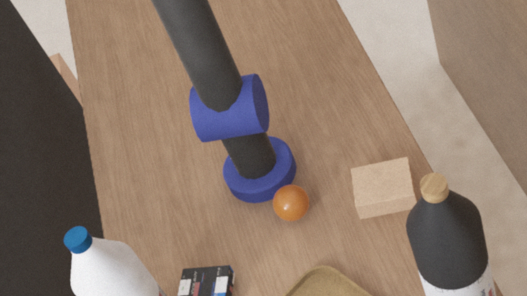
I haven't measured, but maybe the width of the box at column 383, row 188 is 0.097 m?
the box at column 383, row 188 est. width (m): 0.091
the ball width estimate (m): 0.054
